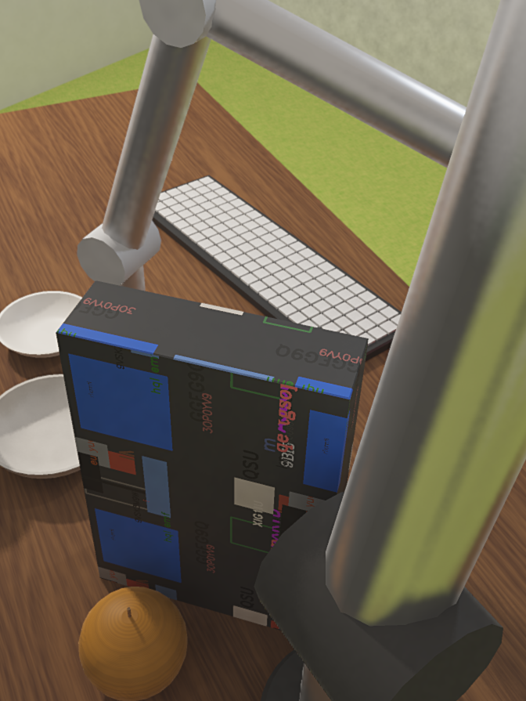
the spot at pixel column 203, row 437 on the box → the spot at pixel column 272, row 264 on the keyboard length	52.3 centimeters
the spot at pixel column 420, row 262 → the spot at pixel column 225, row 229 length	76.3 centimeters
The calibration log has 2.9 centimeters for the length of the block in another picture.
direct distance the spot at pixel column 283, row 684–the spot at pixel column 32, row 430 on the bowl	37.7 centimeters
